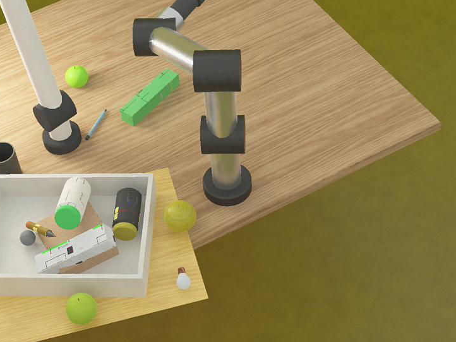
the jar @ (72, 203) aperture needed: 6 centimetres
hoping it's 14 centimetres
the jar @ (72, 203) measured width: 6 centimetres
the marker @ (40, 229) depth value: 221 centimetres
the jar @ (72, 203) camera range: 218 centimetres
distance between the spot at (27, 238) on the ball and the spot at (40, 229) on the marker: 5 centimetres
